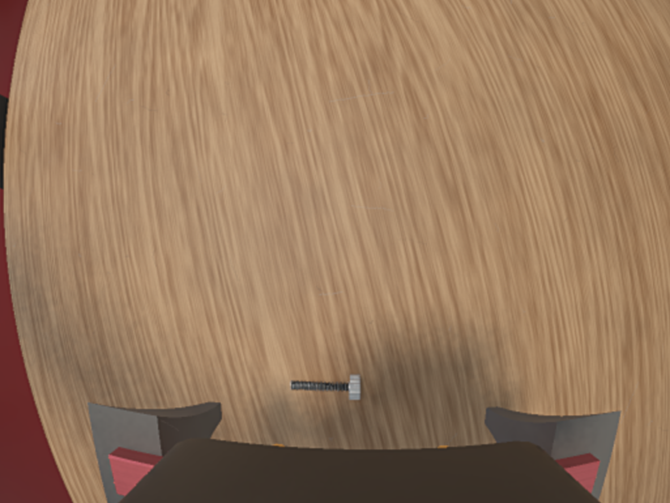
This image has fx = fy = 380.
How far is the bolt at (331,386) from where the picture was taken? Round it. 0.2 meters
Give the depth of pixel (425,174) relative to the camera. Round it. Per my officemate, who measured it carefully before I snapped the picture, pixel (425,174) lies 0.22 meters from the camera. 0.22 meters
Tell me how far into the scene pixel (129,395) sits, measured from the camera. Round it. 0.22 meters
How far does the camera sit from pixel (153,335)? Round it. 0.22 meters
